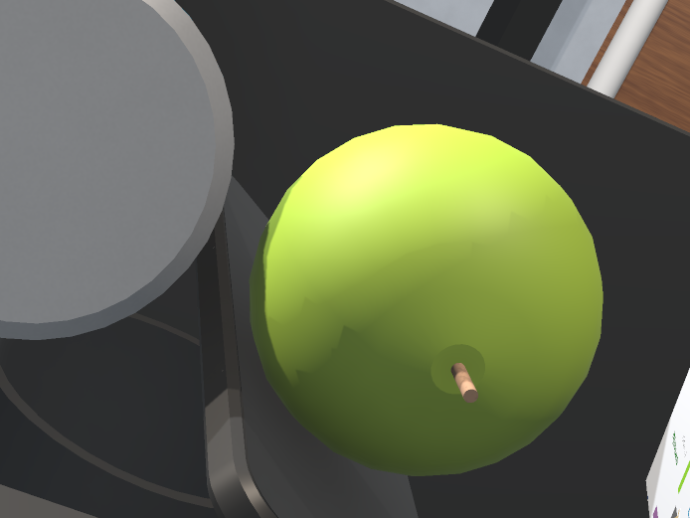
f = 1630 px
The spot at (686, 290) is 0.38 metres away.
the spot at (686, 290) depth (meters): 0.38
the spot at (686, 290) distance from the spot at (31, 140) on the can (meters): 0.19
